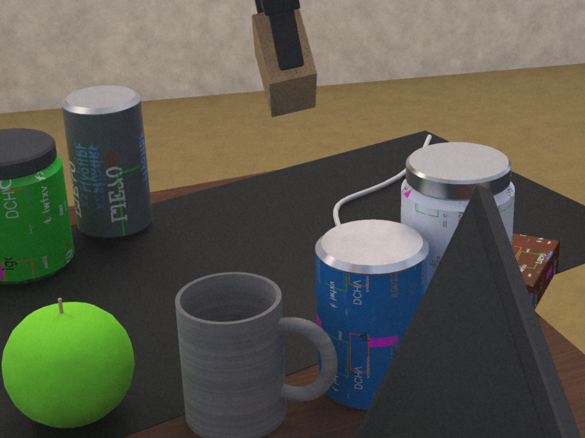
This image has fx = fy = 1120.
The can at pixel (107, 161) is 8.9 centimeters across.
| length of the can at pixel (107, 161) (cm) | 18.4 |
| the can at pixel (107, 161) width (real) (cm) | 8.9 |
